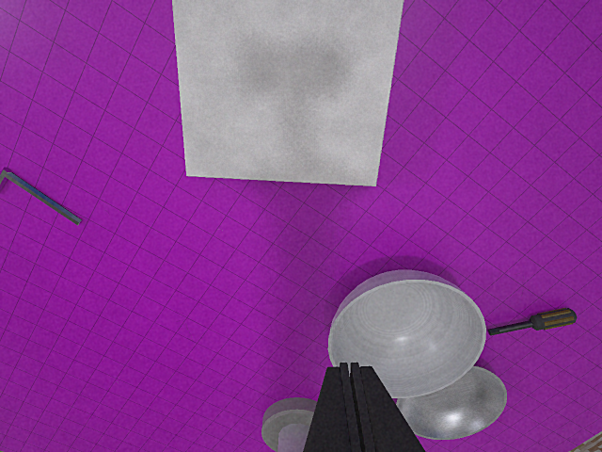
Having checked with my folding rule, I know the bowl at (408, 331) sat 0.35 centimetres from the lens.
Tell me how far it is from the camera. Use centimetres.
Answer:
I think there's been a mix-up: it looks like 43.4 centimetres, not 0.35 centimetres.
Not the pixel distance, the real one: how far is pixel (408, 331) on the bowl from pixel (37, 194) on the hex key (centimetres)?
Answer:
39.5 centimetres.
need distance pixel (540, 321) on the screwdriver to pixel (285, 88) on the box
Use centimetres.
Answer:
35.4 centimetres.
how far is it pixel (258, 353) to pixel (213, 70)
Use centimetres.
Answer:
31.3 centimetres.
